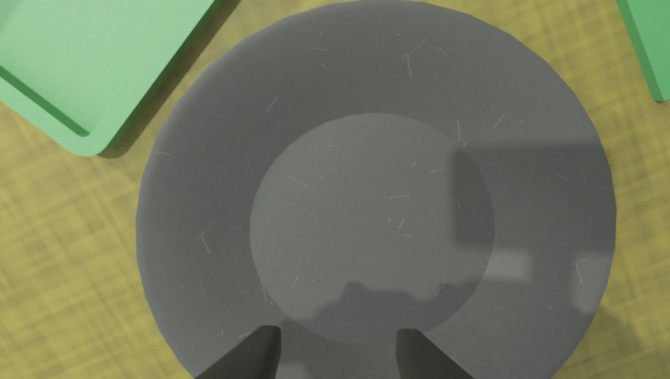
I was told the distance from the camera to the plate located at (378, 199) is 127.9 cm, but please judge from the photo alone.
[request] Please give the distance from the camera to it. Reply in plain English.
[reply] Looks like 17.6 cm.
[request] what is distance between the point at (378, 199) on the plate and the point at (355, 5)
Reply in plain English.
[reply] Somewhere around 6.6 cm.
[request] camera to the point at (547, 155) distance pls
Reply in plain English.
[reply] 16.3 cm, roughly.
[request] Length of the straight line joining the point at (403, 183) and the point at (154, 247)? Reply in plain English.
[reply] Around 8.8 cm.
